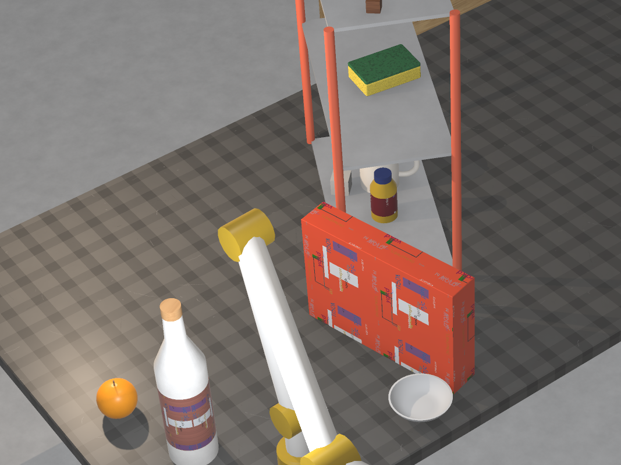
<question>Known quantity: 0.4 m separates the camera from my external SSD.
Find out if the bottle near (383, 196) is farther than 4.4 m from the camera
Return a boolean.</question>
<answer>false</answer>
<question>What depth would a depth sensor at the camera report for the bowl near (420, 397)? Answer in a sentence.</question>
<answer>The z-distance from the camera to the bowl near (420, 397) is 2.6 m.</answer>
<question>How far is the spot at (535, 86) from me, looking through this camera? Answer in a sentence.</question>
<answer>The distance from the camera to the spot at (535, 86) is 3.2 m.</answer>
